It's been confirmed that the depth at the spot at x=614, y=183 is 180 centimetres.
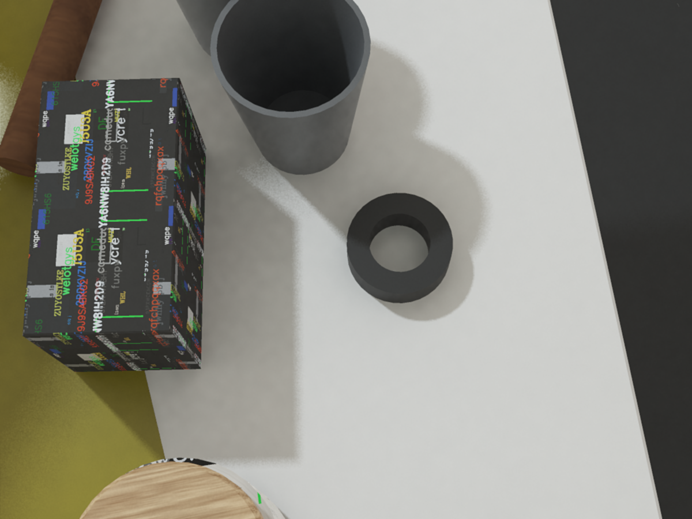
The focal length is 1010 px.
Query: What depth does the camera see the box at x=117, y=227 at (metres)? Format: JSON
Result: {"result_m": 0.629}
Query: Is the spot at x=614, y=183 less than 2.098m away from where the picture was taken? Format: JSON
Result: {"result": true}
